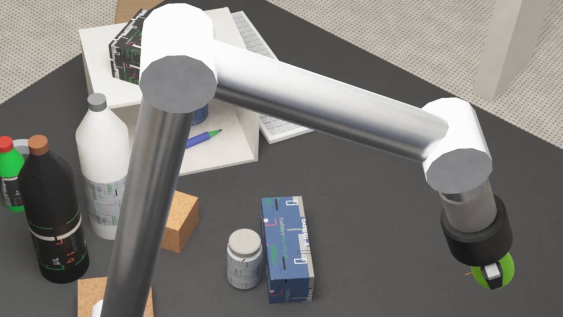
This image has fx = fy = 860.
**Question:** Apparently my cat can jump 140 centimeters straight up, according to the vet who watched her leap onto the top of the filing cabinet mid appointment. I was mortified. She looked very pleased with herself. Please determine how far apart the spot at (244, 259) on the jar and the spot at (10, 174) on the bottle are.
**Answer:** Roughly 46.2 centimeters.

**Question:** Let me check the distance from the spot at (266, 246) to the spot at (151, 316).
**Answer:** Roughly 23.5 centimeters.

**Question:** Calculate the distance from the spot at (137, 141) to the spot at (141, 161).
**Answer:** Roughly 2.5 centimeters.

